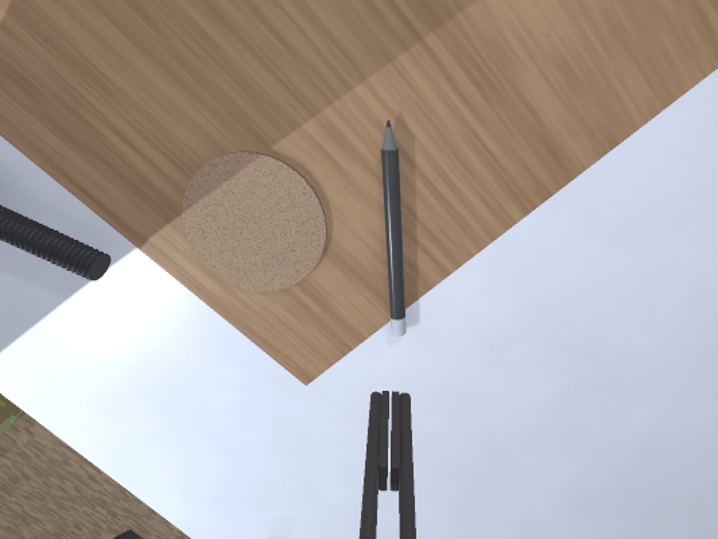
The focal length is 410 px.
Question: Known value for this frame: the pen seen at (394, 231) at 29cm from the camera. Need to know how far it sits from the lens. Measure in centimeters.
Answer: 29cm

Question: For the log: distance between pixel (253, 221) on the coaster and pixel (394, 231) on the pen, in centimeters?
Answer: 10.4cm

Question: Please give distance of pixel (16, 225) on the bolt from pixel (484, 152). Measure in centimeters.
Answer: 32.4cm

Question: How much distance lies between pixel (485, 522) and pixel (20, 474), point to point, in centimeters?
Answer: 212.5cm

